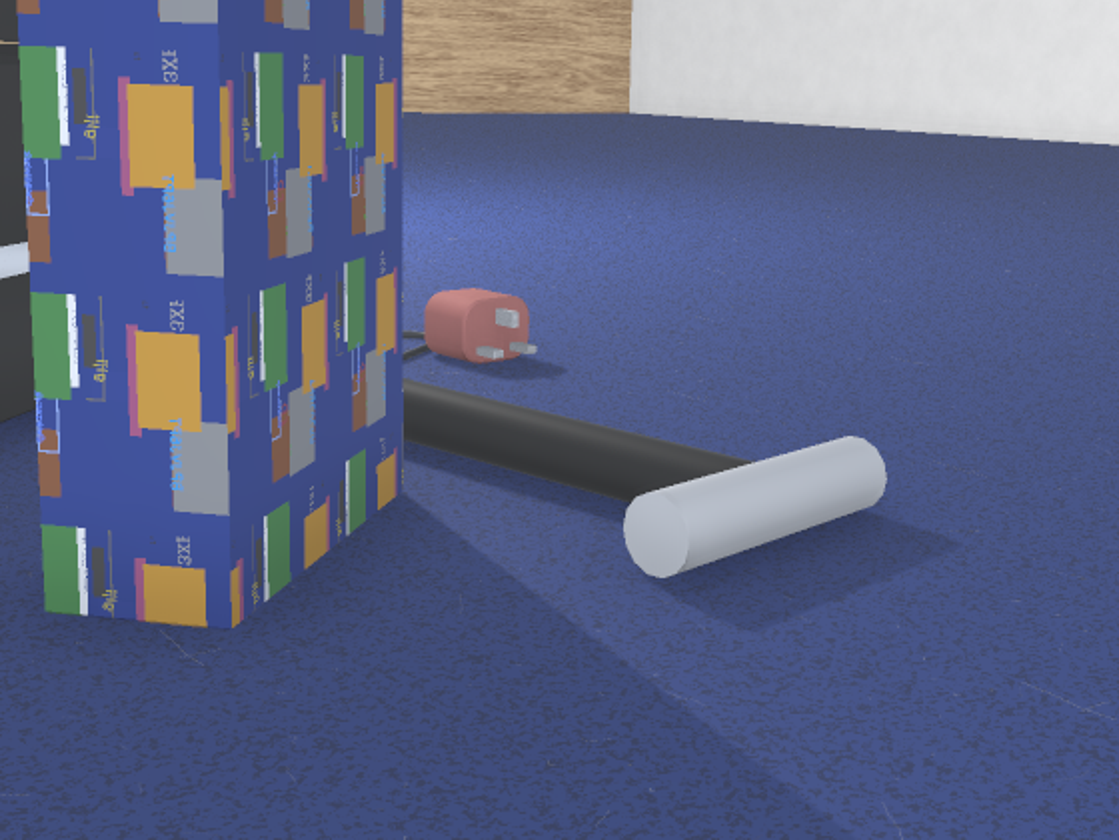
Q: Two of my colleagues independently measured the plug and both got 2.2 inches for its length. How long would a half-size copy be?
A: 1.1 inches
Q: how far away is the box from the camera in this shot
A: around 16.2 inches
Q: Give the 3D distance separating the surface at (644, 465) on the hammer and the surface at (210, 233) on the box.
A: around 7.6 inches
